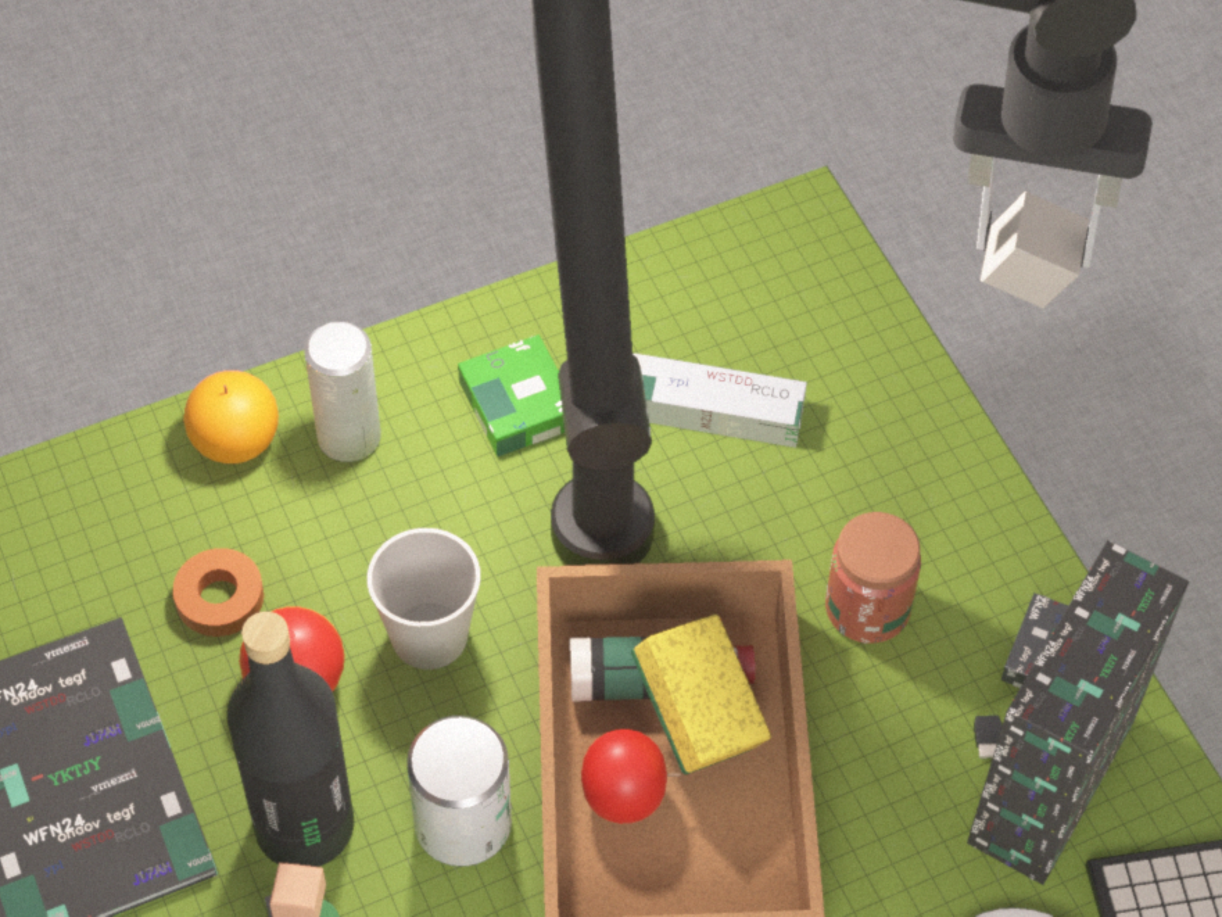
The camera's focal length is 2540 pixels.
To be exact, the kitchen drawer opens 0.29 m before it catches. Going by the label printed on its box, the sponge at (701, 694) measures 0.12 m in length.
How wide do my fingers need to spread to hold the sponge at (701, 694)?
0.08 m wide.
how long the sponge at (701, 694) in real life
0.12 m end to end.
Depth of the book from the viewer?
2.21 m from the camera.
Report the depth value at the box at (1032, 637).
2.3 m.
